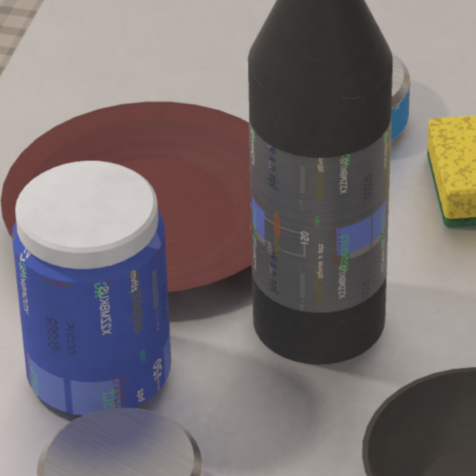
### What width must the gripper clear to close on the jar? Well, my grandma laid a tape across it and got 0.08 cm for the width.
That 0.08 cm doesn't fit this picture. I'd estimate 0.08 m.

